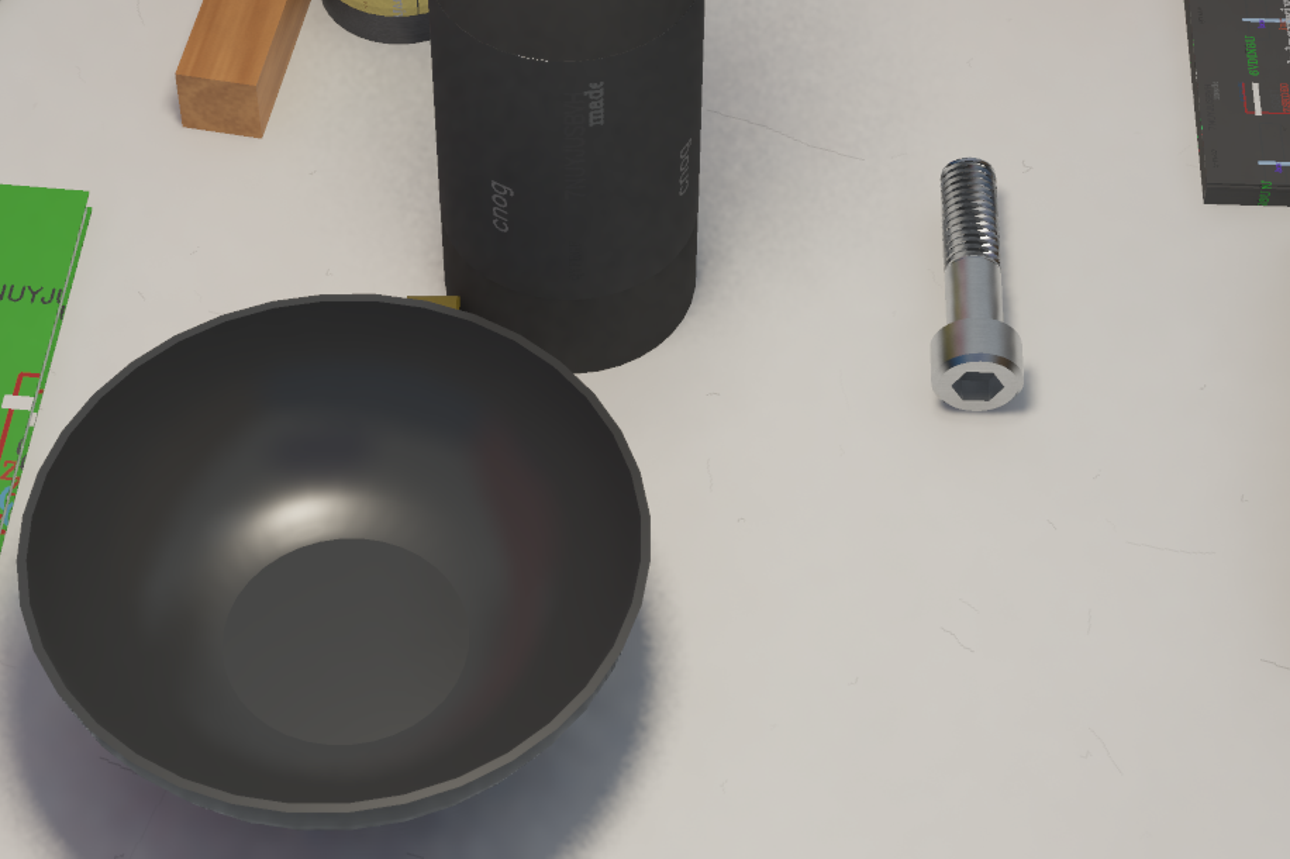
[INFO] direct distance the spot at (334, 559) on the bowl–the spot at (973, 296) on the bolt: 23 cm.
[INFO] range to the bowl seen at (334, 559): 110 cm.
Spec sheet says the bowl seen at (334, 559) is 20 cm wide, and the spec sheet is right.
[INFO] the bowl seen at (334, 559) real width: 20 cm.
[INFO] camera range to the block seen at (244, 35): 126 cm.
